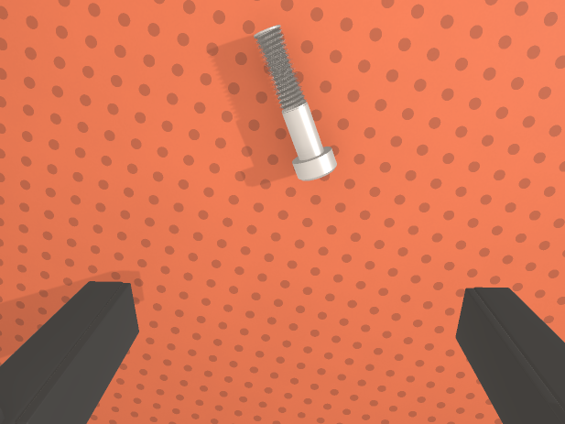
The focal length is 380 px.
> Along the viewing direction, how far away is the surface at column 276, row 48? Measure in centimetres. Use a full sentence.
Measured from the camera, the surface at column 276, row 48 is 12.6 centimeters away.
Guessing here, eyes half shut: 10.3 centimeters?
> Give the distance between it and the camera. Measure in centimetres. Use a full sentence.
The distance between the lens and the surface at column 276, row 48 is 12.6 centimeters.
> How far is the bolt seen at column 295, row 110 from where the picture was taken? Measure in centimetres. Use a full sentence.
The depth at the bolt seen at column 295, row 110 is 13.1 centimeters.
